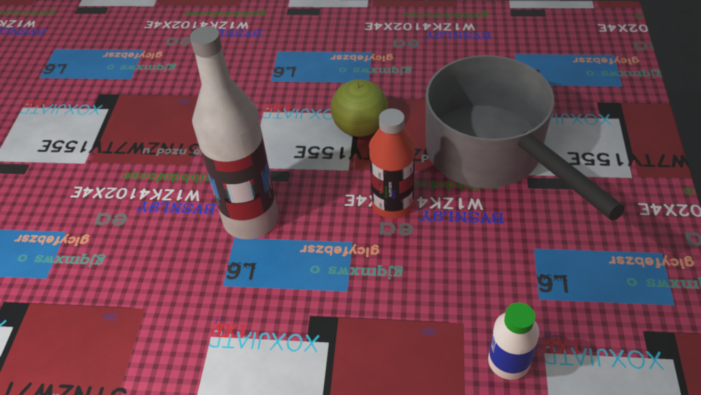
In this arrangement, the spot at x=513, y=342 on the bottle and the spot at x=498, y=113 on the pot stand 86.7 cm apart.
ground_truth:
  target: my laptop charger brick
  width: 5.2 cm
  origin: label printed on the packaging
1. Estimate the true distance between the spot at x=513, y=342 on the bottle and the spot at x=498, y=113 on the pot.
86.7 cm
